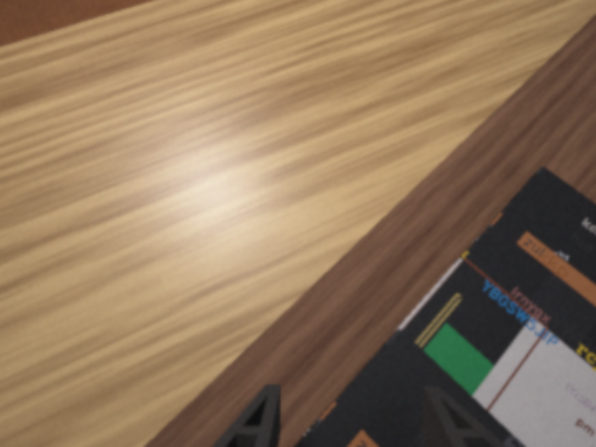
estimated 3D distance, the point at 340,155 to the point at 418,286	7.7 centimeters
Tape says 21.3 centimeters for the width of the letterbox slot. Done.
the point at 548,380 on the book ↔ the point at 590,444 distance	2.5 centimeters
